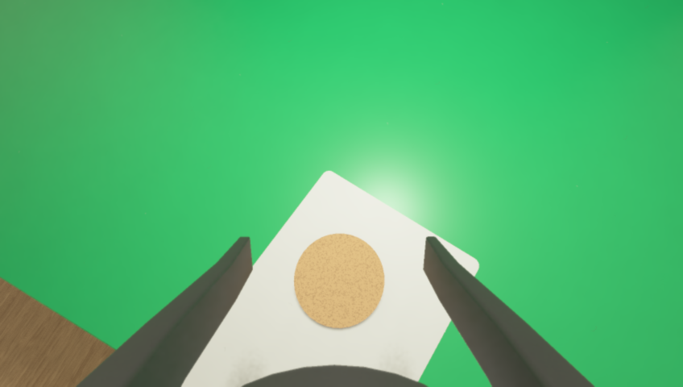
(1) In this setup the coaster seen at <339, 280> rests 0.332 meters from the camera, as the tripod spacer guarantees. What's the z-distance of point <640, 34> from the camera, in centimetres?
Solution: approximately 42.5 cm
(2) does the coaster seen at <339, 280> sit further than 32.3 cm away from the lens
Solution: yes
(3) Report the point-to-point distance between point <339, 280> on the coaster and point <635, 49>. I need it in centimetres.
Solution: approximately 51.6 cm
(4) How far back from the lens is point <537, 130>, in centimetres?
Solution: approximately 38.4 cm
